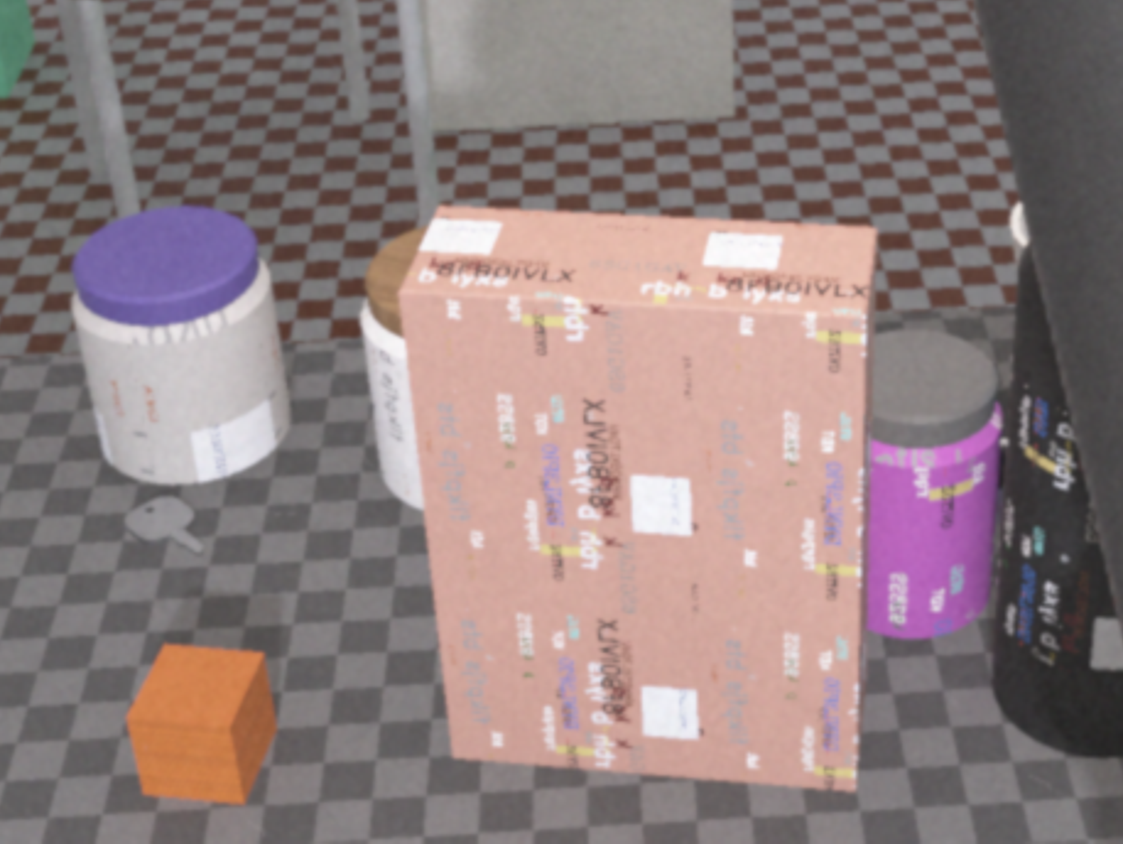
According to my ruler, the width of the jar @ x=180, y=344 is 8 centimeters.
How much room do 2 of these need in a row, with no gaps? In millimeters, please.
160
